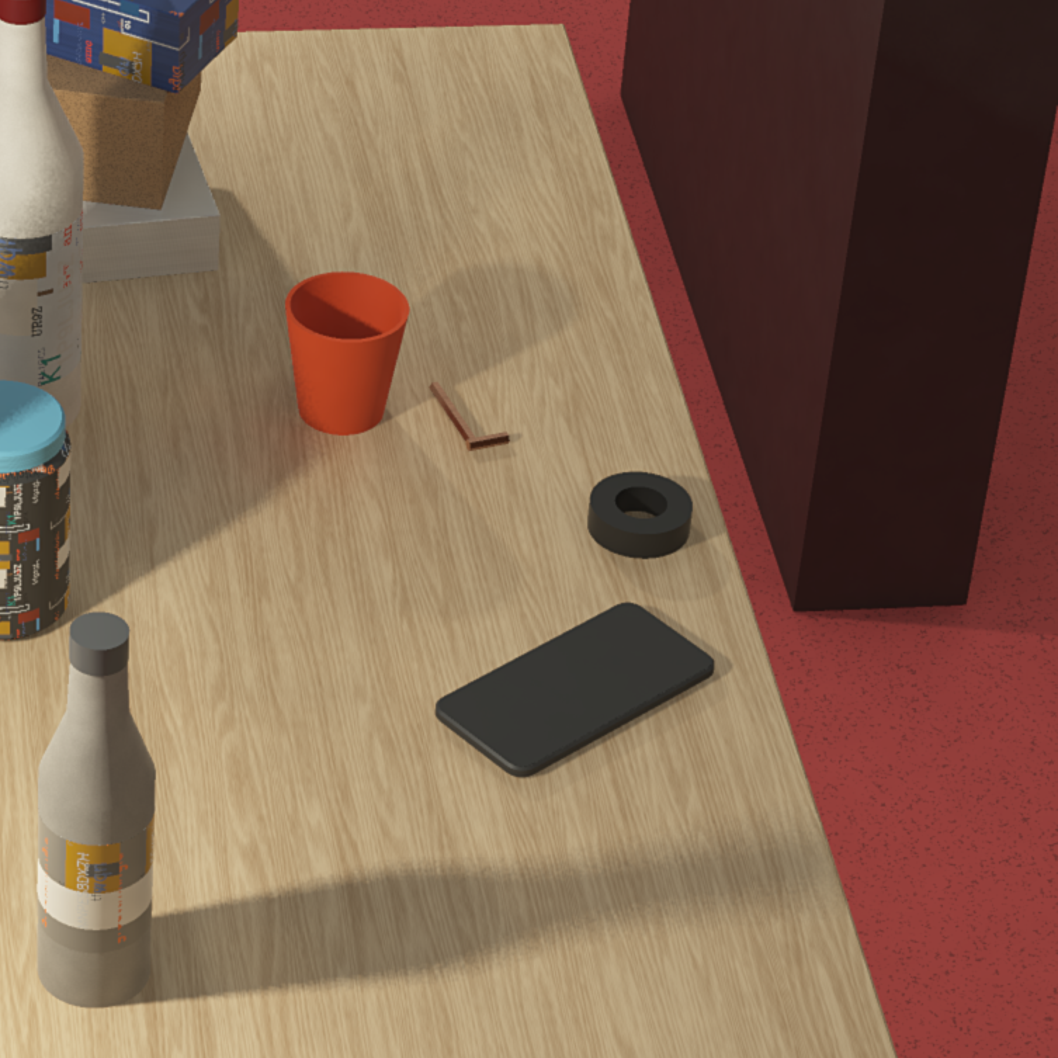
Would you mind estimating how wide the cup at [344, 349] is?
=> 0.07 metres
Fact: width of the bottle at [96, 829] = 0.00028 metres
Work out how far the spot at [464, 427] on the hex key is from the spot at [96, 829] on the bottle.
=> 0.57 metres
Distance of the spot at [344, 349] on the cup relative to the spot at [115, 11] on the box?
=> 0.29 metres
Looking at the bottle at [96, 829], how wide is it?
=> 0.00028 metres can't be right. It looks like about 0.06 metres.
